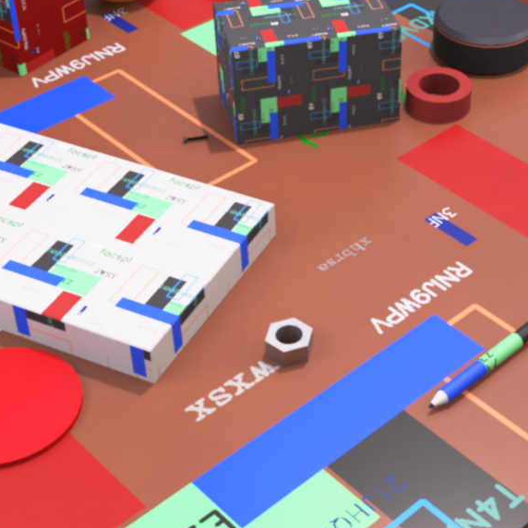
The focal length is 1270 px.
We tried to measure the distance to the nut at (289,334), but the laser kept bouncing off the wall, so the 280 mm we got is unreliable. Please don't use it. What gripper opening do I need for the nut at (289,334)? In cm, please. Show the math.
Depth ≈ 75.0 cm
Endpoints: (265, 342), (312, 342)
Span in pixels = 312 − 265 = 47 px
Actual span = depth × span in pixels / focal length = 75.0 × 47 / 1270 = 2.8 cm
